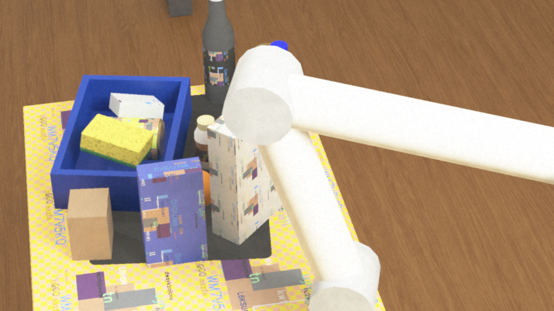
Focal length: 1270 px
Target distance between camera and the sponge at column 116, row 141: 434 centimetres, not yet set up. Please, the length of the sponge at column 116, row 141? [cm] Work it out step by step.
Depth ≈ 214.6 cm
Edges: (83, 130), (149, 151)
Span in pixels = sqrt((149 - 83)^2 + (151 - 130)^2) = 69 px
Real span = depth * span in pixels / focal length = 214.6 * 69 / 1270 = 11.7 cm
